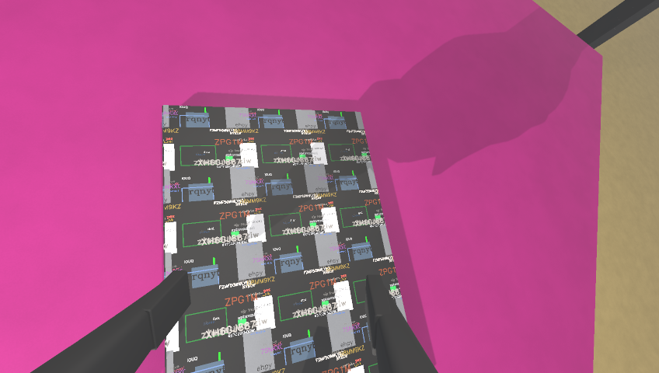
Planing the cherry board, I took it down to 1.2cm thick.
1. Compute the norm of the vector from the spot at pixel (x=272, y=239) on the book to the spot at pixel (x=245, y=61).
16.8cm
